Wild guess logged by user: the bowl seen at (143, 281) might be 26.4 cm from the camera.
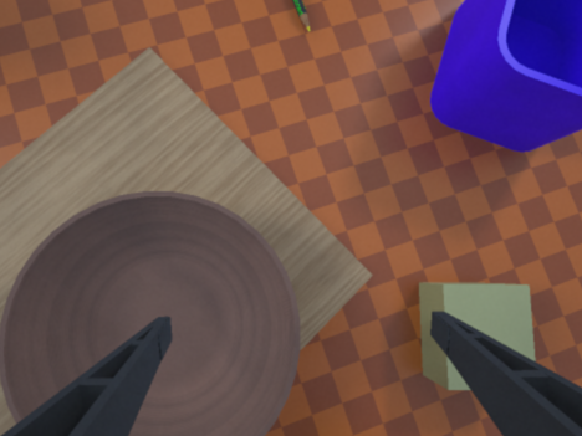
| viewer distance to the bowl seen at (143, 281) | 23.4 cm |
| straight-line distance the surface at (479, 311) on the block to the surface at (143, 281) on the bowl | 20.8 cm |
